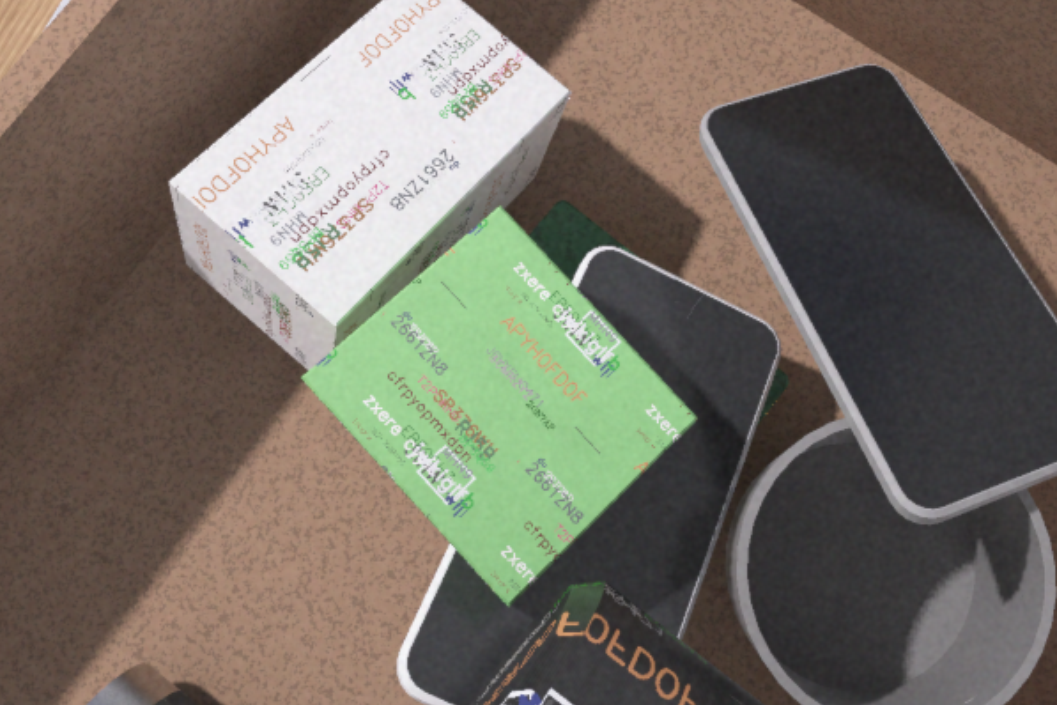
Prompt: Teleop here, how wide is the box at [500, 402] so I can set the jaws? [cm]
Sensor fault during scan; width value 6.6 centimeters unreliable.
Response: Around 8.3 centimeters.

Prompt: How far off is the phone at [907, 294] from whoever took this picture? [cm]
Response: Around 36.8 centimeters.

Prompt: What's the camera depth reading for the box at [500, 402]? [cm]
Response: Around 34.1 centimeters.

